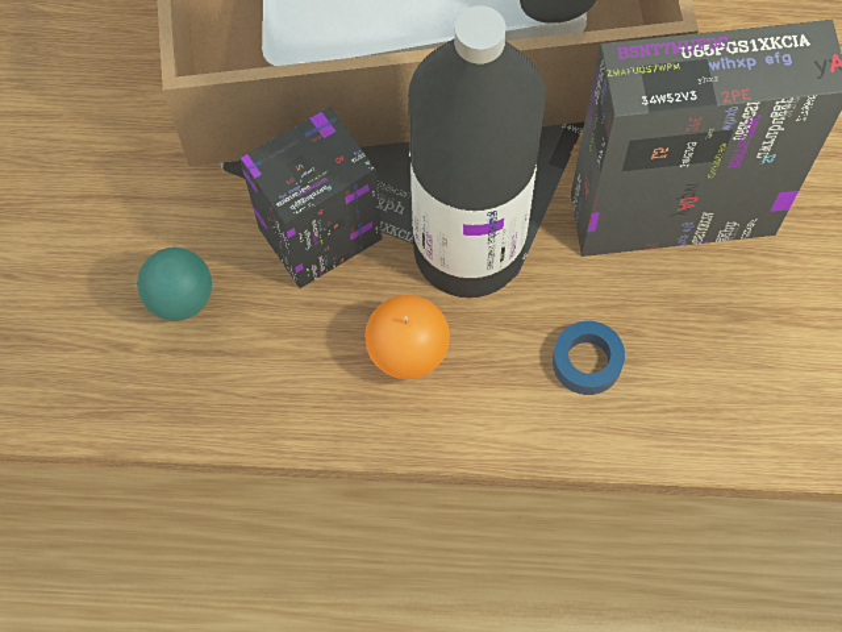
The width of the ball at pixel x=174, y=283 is 5 centimeters.
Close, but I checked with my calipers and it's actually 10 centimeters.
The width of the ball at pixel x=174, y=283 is 10 centimeters.
